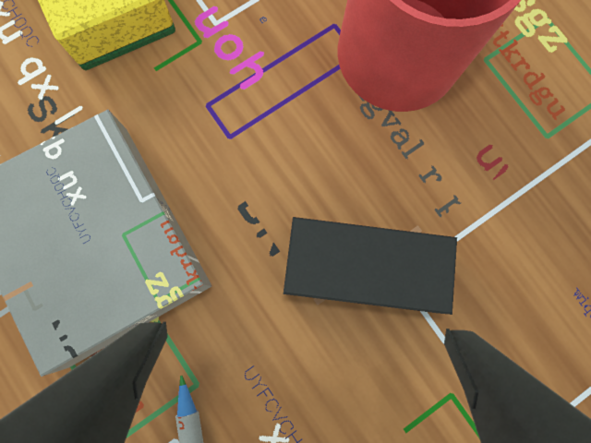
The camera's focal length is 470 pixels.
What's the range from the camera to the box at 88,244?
212 millimetres
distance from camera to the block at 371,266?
217 millimetres
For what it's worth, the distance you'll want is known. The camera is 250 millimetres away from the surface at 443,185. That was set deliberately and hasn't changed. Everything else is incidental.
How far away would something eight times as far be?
2000 millimetres
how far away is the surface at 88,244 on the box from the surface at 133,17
114 millimetres
